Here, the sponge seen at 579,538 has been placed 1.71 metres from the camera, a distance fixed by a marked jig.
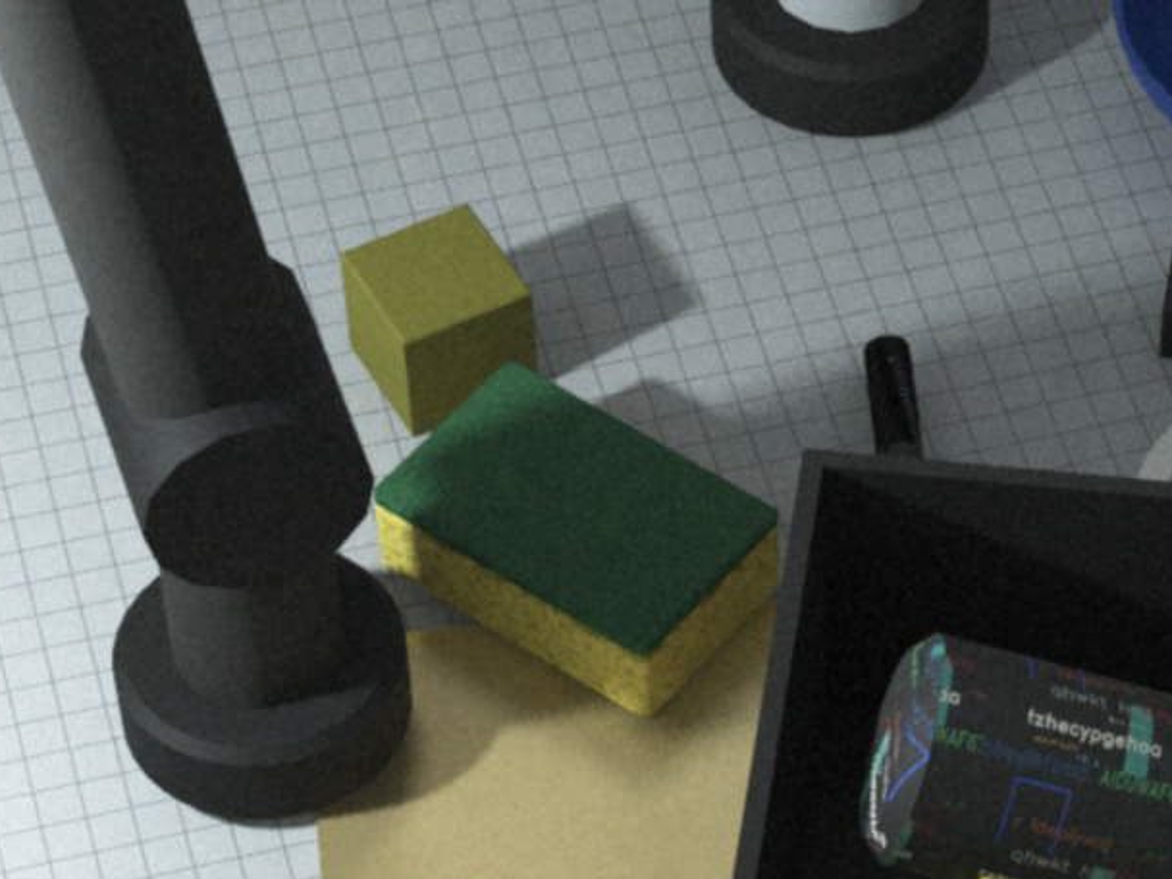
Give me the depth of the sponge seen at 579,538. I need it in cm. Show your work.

Depth ≈ 171.0 cm (from the question)
So the depth is 171.0 cm.
